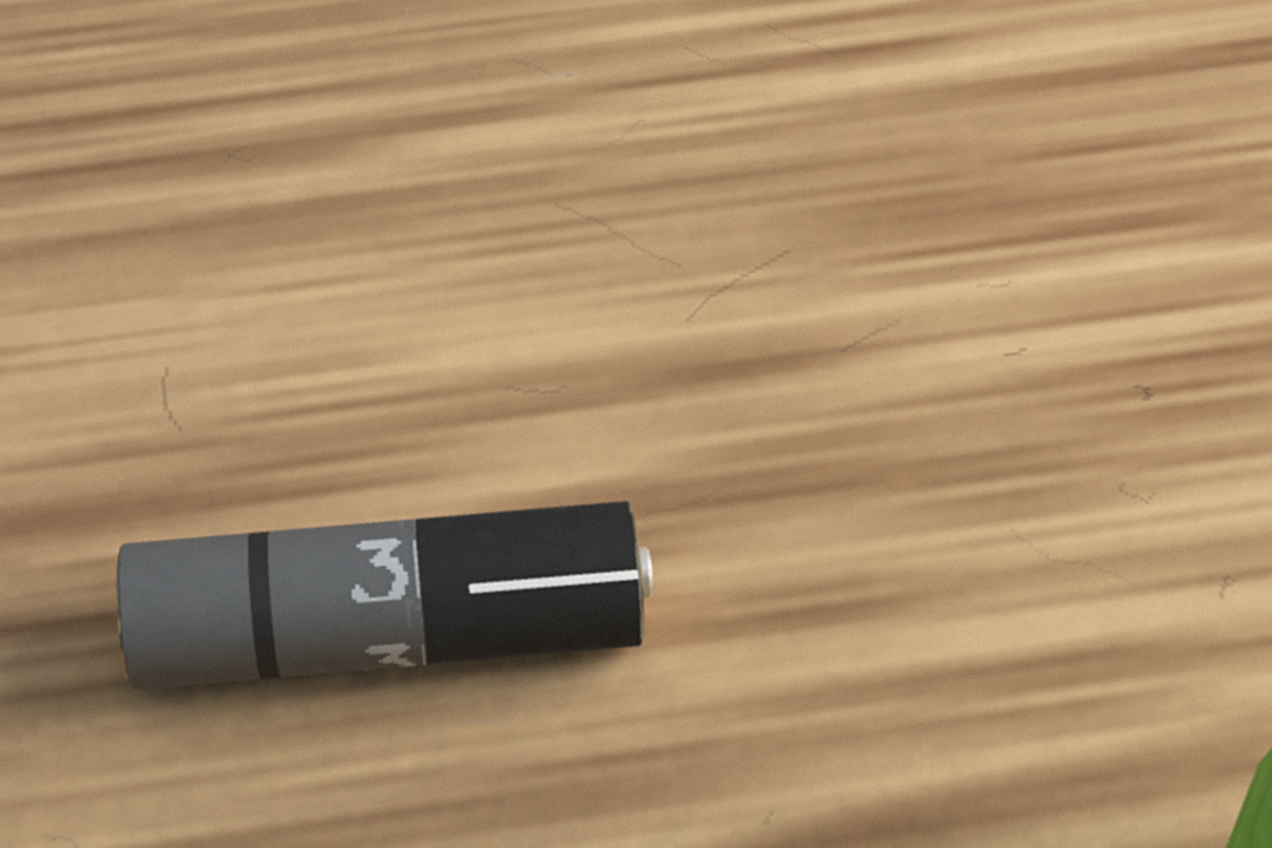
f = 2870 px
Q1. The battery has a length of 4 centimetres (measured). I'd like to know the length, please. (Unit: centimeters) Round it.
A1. 4 centimetres

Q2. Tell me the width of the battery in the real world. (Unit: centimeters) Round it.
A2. around 1 centimetre

